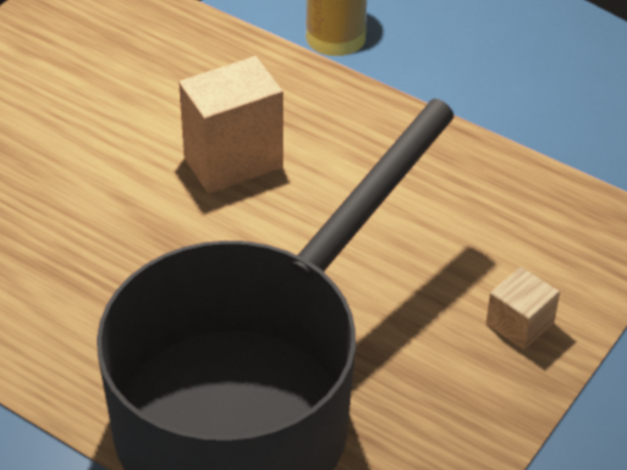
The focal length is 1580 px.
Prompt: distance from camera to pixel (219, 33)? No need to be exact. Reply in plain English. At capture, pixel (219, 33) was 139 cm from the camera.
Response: 139 cm from the camera.

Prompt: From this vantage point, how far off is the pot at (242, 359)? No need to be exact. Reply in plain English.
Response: 113 cm from the camera.

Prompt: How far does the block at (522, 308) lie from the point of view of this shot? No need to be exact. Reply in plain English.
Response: The camera is 113 cm from the block at (522, 308).

